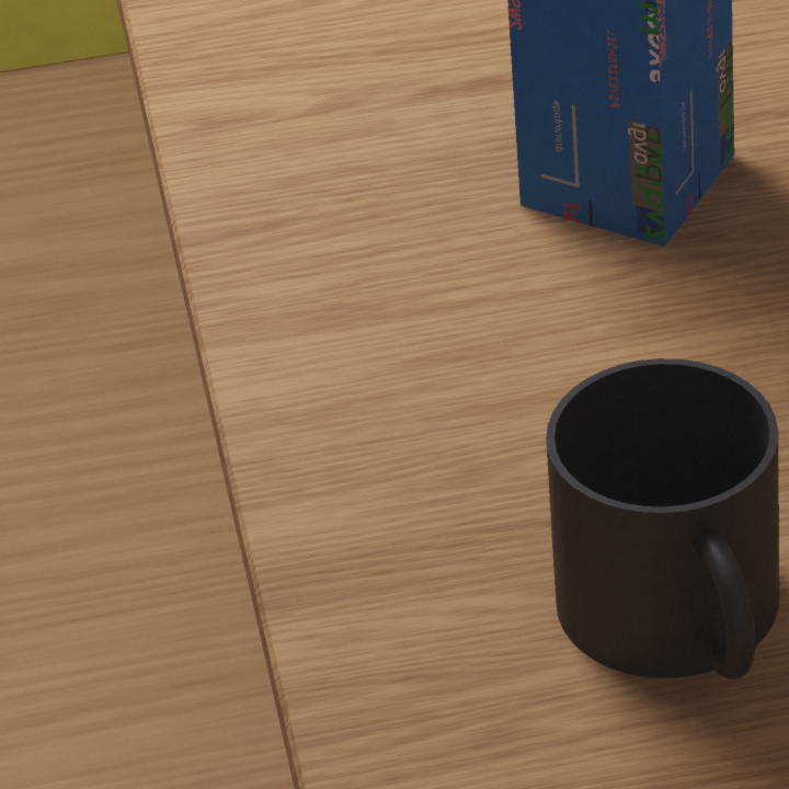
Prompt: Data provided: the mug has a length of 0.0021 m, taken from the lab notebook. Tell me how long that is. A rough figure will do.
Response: 0.0021 m can't be right. It looks like about 0.1 m.

